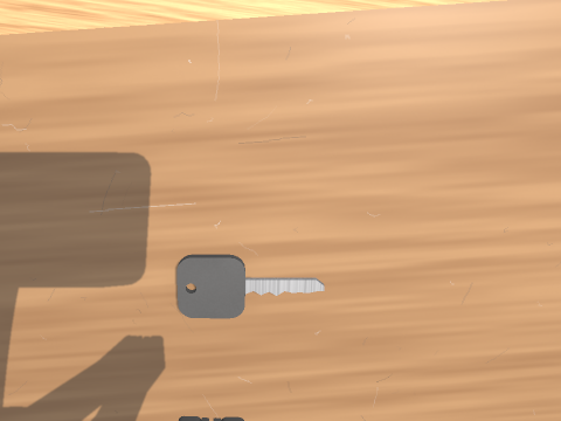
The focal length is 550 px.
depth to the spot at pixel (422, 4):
17.3 centimeters
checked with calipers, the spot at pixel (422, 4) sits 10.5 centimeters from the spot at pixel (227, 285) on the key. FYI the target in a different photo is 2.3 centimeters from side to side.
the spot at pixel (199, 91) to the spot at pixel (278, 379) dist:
10.6 centimeters
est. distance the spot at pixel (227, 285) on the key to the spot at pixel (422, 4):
10.5 centimeters
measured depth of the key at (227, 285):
18.1 centimeters
